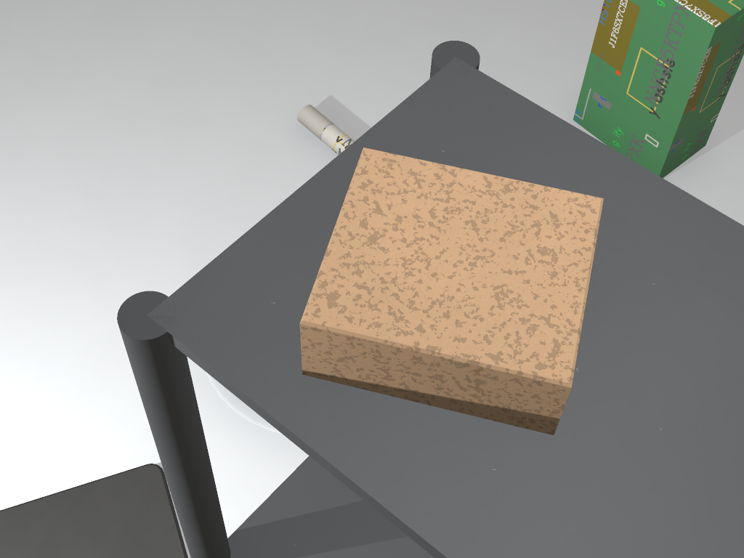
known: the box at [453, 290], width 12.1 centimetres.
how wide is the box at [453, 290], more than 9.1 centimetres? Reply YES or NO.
YES
